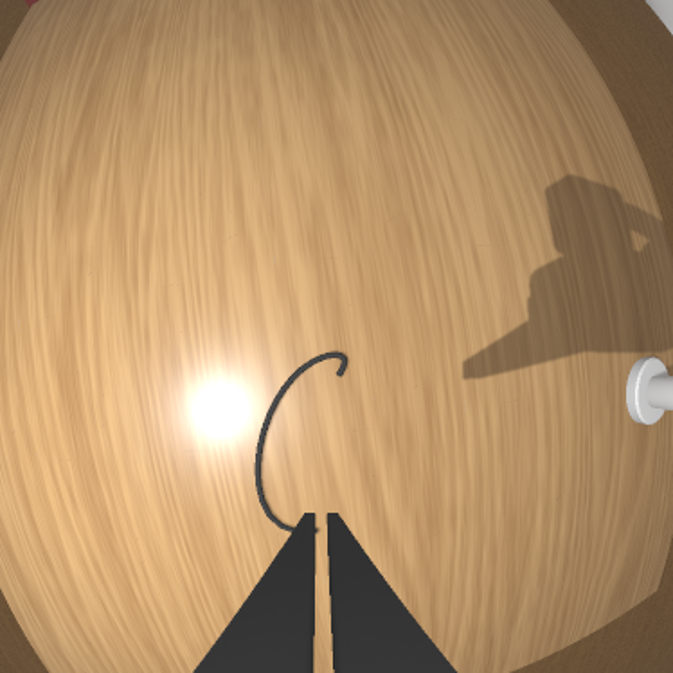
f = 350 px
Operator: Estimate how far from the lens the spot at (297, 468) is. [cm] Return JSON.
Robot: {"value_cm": 32.1}
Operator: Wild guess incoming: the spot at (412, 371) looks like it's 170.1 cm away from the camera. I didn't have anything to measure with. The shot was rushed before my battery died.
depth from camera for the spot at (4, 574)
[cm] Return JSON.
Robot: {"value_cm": 27.9}
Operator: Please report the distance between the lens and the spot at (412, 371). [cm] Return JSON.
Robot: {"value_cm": 33.3}
